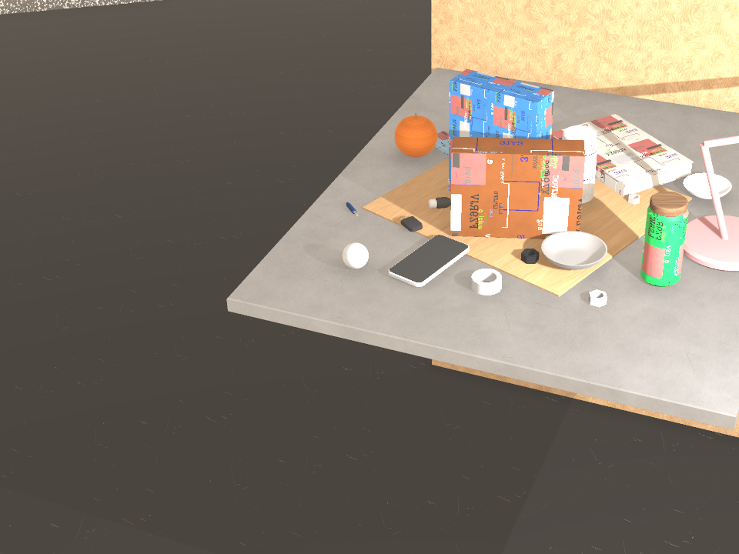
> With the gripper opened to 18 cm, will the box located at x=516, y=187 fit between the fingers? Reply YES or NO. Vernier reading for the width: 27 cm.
NO
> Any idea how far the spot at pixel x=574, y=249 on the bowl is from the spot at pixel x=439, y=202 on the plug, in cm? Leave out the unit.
33
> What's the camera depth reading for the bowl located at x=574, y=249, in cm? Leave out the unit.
262
